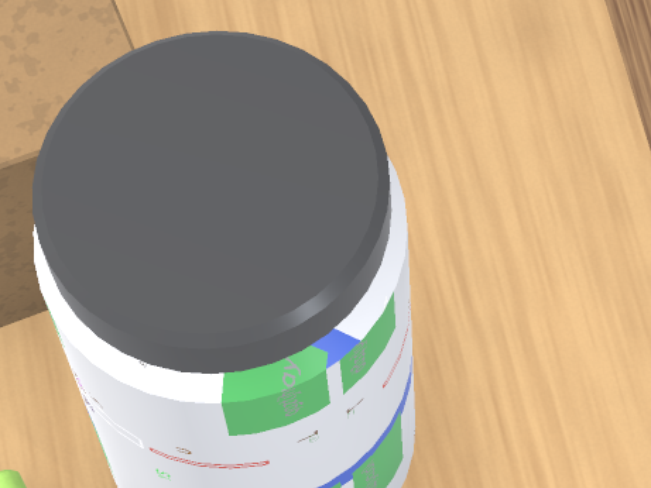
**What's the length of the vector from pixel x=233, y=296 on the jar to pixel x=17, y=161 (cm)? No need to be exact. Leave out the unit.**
9

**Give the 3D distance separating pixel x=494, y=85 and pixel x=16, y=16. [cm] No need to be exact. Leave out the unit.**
13

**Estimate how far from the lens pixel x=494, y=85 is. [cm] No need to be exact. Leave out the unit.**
55

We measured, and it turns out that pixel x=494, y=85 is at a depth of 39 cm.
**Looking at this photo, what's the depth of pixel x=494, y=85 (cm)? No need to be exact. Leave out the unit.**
39

